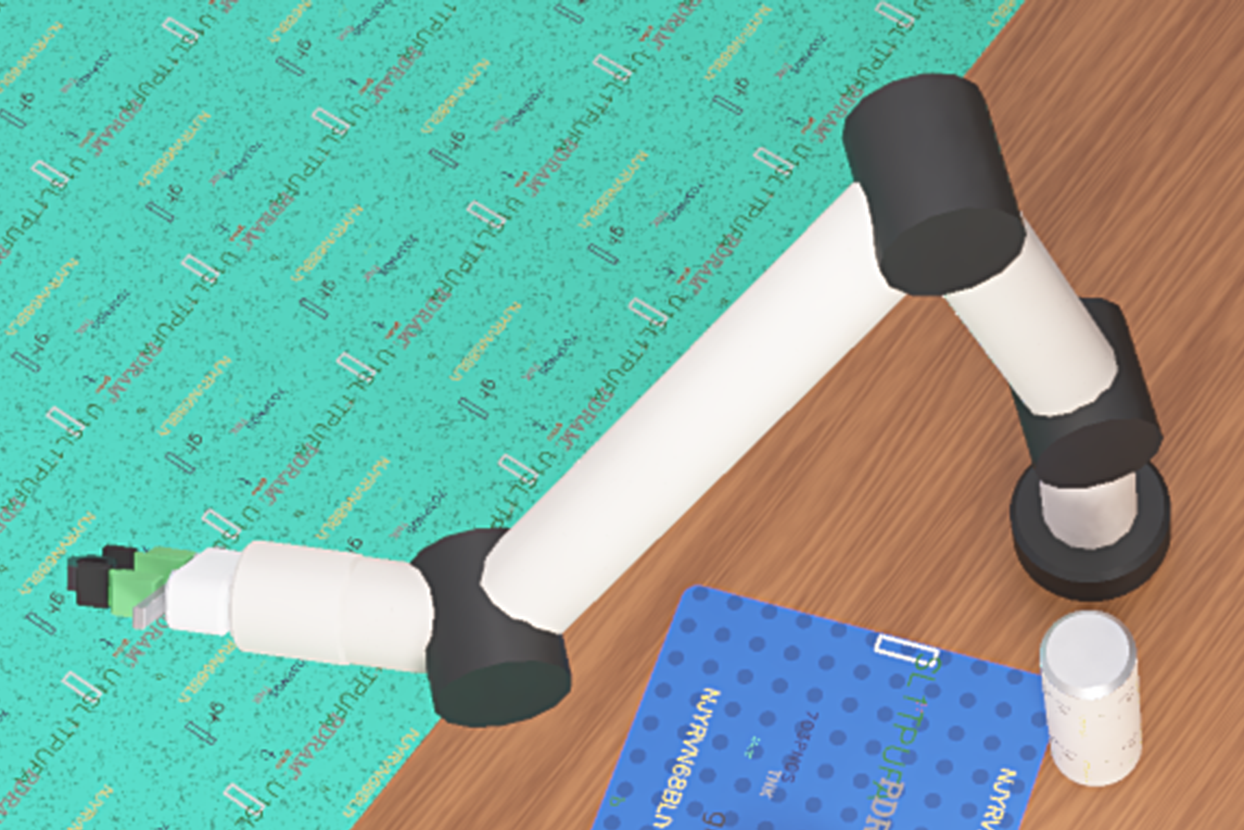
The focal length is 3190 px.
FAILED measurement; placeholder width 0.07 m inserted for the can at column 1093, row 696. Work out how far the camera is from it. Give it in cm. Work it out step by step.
Physical span ≈ 5.1 cm
Opposite edges: (1045, 701), (1138, 695)
Apparent span = √((1138 - 1045)² + (701 - 695)²) = 93 px
Depth = focal length × physical span / apparent span = 3190 × 5.1 / 93 = 174.9 cm
